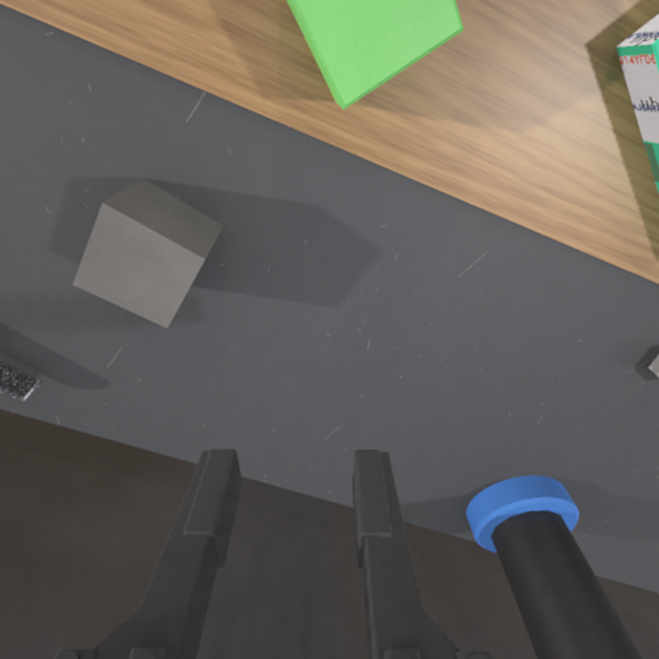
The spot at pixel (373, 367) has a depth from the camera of 244 millimeters.
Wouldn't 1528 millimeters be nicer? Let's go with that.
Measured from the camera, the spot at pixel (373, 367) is 244 millimeters away.
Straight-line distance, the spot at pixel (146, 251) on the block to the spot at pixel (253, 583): 457 millimeters.
